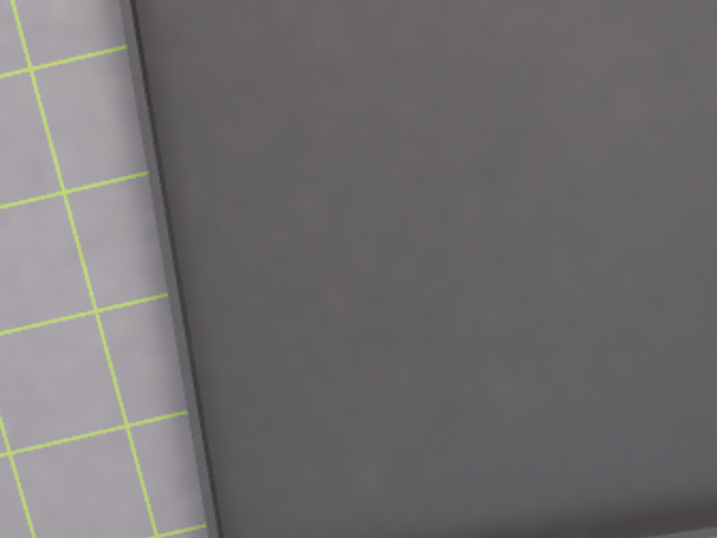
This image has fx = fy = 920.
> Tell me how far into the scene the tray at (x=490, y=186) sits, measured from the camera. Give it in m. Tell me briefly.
The camera is 0.248 meters from the tray at (x=490, y=186).
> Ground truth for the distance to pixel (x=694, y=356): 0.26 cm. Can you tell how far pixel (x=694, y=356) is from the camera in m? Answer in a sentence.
I think there's been a mix-up: it looks like 0.26 meters, not 0.26 cm.
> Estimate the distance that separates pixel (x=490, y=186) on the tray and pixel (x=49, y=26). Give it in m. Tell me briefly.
0.124 meters
